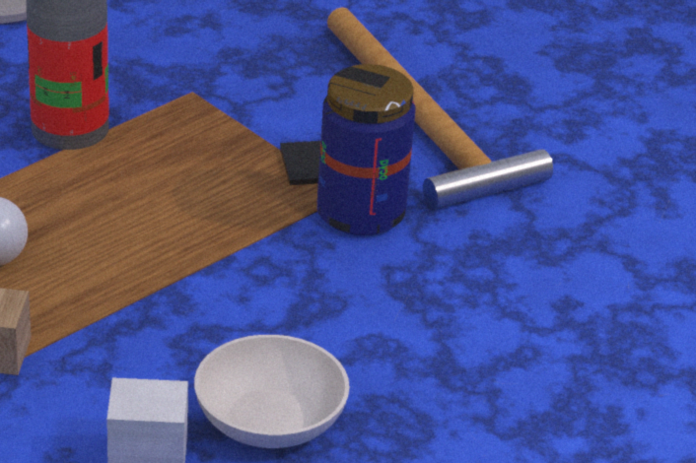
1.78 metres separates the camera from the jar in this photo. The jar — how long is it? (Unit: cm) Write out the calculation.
Depth ≈ 178.0 cm (from the question)
Endpoints: (361, 235), (371, 64)
Size in the image = √((371 - 361)² + (235 - 64)²) = 171 px
Focal length ≈ 2180 px
Real size = depth × size in the image / focal length = 178.0 × 171 / 2180 = 14.0 cm
